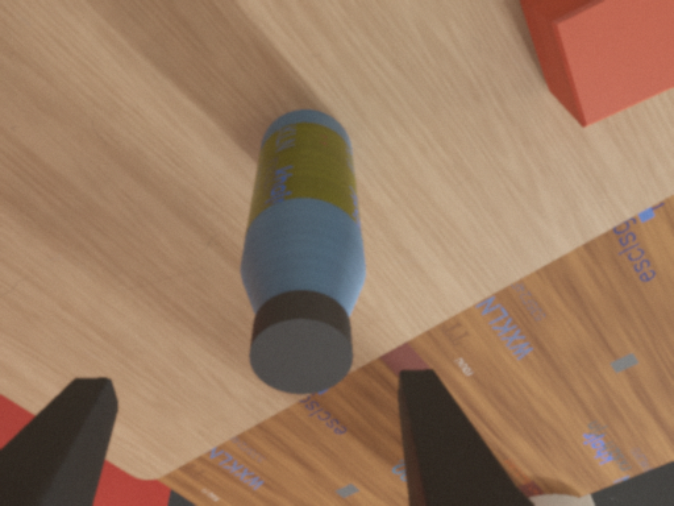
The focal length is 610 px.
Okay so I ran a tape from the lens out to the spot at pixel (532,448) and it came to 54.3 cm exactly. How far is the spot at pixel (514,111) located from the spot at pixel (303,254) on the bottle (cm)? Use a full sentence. The vector from the spot at pixel (303,254) on the bottle to the spot at pixel (514,111) has a length of 18.7 cm.
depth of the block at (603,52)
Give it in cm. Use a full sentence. Seen from the camera, the block at (603,52) lies at a depth of 28.2 cm.
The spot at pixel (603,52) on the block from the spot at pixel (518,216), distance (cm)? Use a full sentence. The Euclidean distance from the spot at pixel (603,52) on the block to the spot at pixel (518,216) measures 13.8 cm.
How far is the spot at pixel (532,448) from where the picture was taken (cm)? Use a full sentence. The spot at pixel (532,448) is at a depth of 54.3 cm.
